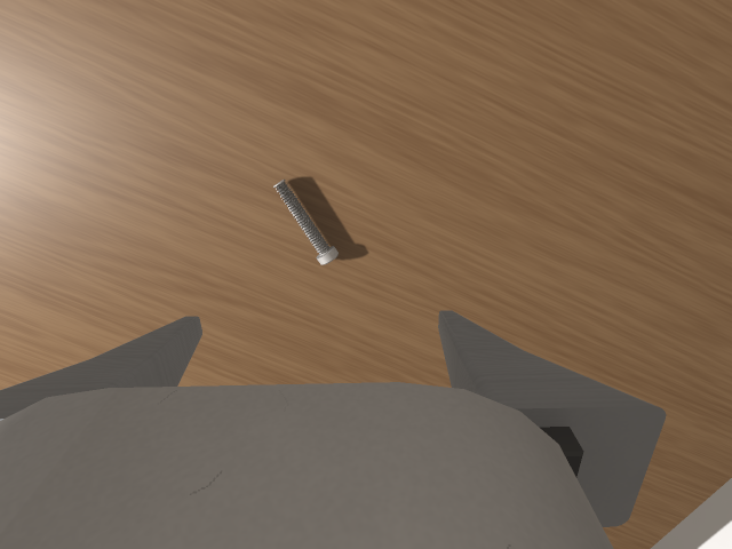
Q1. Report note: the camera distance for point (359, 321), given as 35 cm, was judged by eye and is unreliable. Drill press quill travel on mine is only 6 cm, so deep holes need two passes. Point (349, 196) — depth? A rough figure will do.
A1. 24 cm.

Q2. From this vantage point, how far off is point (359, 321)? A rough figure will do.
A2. 27 cm.

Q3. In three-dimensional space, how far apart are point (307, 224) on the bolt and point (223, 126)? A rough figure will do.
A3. 7 cm.

